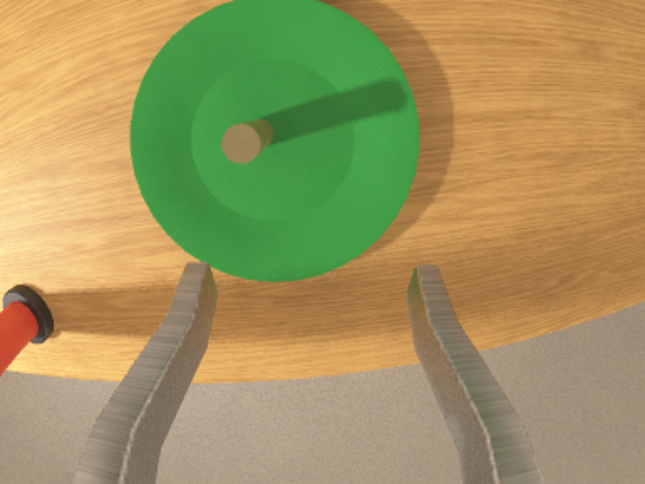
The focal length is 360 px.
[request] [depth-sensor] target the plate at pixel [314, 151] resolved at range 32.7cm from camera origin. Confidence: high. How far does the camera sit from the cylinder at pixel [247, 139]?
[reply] About 23.7cm
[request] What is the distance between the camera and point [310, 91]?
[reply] About 30.6cm
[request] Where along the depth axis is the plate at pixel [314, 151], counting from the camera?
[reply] 32.7cm
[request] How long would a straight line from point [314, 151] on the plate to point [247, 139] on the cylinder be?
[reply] About 10.1cm
